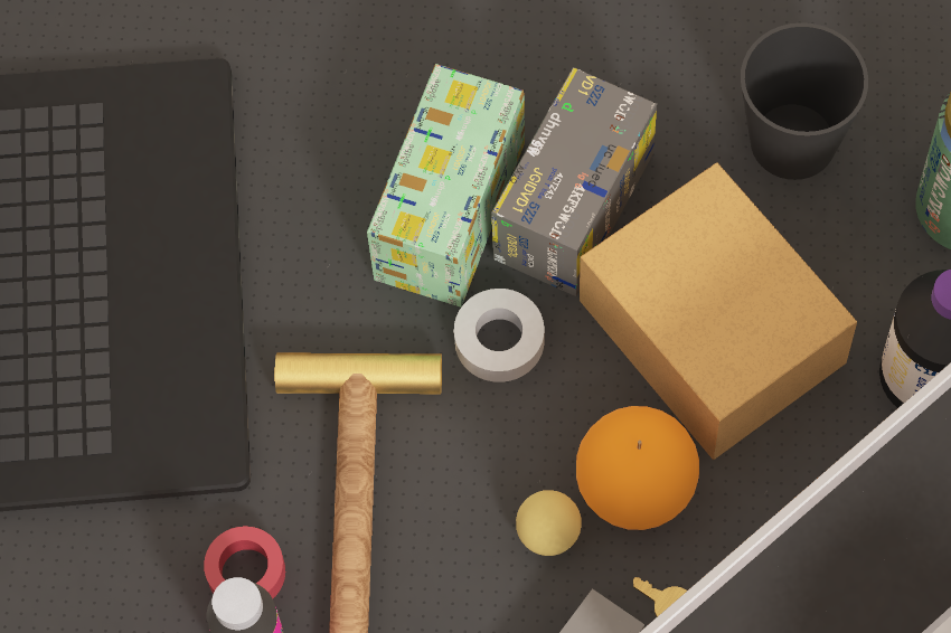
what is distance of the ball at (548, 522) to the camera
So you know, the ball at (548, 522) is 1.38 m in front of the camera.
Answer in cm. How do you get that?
Depth ≈ 138.0 cm, as given
So the depth is 138.0 cm.
